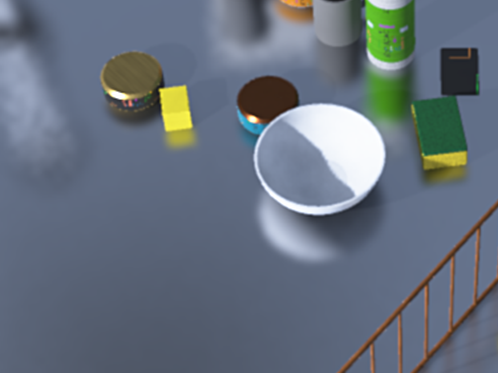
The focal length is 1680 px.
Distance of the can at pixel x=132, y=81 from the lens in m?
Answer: The can at pixel x=132, y=81 sits about 2.31 m away.
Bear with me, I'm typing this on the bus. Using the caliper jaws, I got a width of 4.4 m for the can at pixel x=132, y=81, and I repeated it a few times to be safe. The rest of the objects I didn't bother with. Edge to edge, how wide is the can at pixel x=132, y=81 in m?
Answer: That 4.4 m doesn't fit this picture. I'd estimate 0.09 m.
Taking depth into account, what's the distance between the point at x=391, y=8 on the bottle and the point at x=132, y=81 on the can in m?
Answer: They're about 0.37 m apart.
